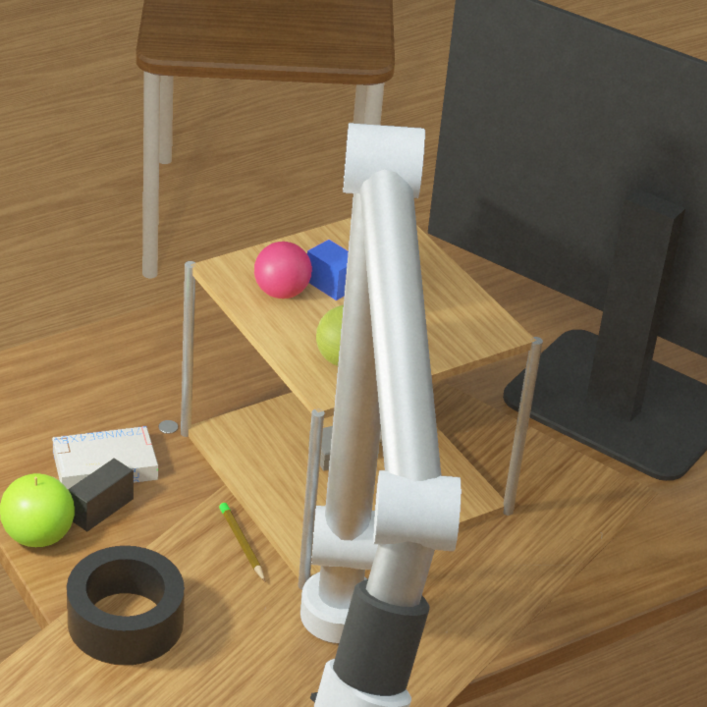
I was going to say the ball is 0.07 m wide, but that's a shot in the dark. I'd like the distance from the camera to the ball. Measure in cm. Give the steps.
Physical size ≈ 5.4 cm
Endpoints: (254, 270), (310, 270)
Size in the image = 310 - 254 = 56 px
Focal length ≈ 1950 px
Depth = focal length * physical size / size in the image = 1950 * 5.4 / 56 = 188.0 cm
